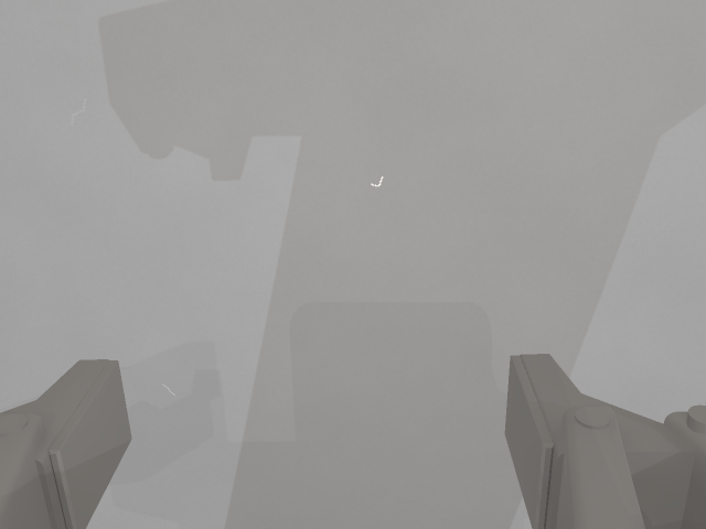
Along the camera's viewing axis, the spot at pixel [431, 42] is 15.8 centimetres out.
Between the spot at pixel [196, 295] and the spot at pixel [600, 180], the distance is 10.5 centimetres.
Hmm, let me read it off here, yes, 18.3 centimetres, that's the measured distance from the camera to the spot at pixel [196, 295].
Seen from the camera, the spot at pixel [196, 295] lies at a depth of 18.3 centimetres.
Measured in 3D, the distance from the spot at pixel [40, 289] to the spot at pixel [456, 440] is 11.8 centimetres.
